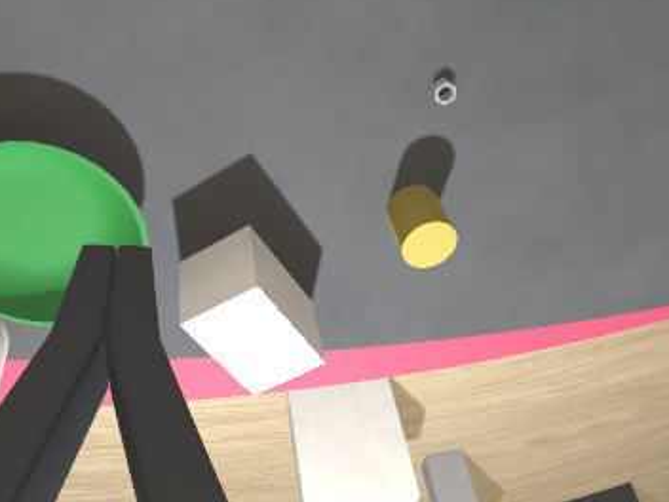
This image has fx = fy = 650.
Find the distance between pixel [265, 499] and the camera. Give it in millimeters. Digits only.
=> 2132
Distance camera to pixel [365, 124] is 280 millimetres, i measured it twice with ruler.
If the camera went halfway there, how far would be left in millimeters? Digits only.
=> 140
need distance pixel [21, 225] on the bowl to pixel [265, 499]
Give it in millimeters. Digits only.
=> 2008
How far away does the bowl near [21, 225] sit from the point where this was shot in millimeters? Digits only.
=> 273
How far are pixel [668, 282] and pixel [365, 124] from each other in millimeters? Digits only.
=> 254
